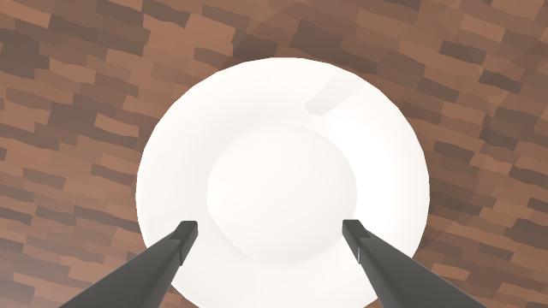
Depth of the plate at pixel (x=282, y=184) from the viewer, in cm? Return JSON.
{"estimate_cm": 19.8}
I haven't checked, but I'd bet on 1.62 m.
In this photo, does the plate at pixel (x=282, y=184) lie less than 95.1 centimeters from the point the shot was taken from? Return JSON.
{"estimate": true}
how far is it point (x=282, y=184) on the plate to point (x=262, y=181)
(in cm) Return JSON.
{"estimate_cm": 1.4}
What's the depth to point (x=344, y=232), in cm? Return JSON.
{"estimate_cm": 15.3}
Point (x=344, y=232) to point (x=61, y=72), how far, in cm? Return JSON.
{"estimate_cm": 20.4}
